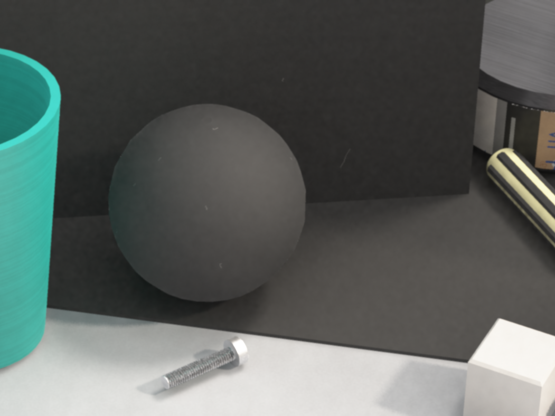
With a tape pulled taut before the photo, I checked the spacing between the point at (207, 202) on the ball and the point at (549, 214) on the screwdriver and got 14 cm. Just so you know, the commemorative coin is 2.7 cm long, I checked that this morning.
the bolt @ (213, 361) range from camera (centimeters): 66.4
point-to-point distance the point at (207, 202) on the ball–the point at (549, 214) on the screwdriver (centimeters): 14
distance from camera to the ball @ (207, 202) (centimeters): 65.3
